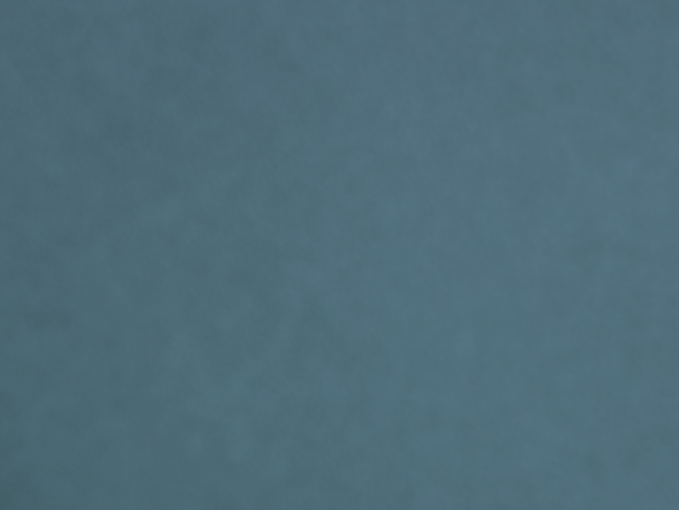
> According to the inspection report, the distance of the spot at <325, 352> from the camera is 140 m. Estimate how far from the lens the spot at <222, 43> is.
About 126 millimetres.
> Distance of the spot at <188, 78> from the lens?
About 131 millimetres.
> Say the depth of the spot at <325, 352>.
That 140 m doesn't fit this picture. I'd estimate 136 millimetres.
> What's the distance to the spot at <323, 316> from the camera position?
About 134 millimetres.
